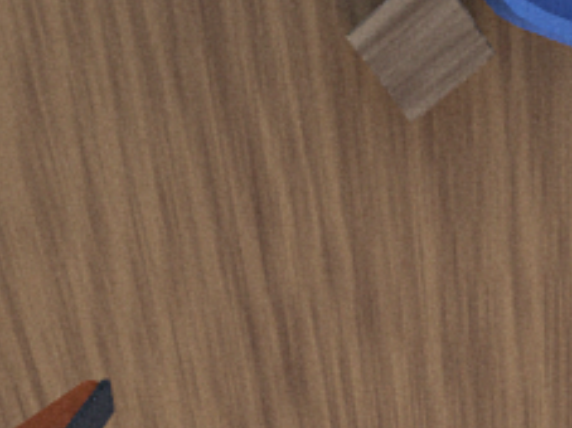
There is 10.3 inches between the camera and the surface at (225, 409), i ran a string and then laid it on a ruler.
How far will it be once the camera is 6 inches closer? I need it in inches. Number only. 4.3
